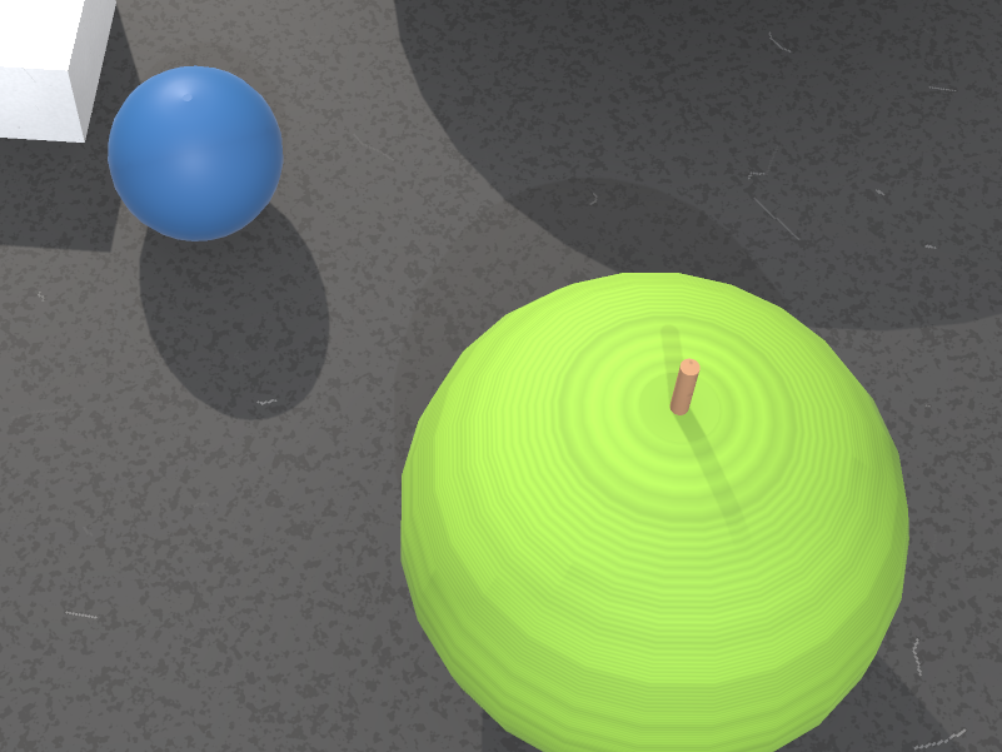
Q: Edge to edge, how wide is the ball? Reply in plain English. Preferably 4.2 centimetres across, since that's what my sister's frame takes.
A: I'd say 3.1 centimetres.
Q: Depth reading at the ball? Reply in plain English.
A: Roughly 30.5 centimetres.
